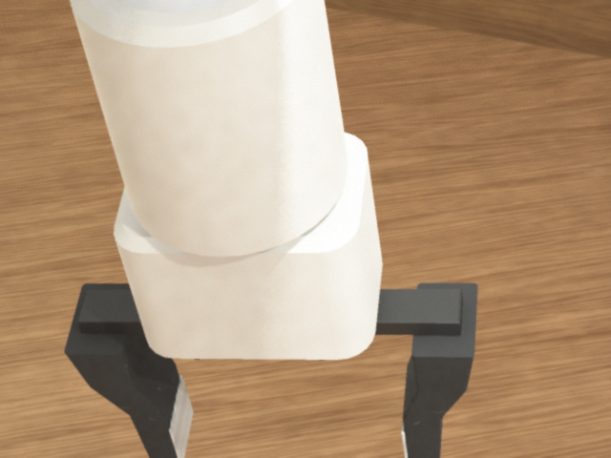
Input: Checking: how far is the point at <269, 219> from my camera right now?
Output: 0.372 meters
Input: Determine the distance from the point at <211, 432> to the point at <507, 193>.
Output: 0.878 meters
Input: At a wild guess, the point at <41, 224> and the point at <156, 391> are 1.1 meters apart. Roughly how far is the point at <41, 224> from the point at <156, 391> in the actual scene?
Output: 2.311 meters
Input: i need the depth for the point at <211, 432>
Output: 2.179 meters
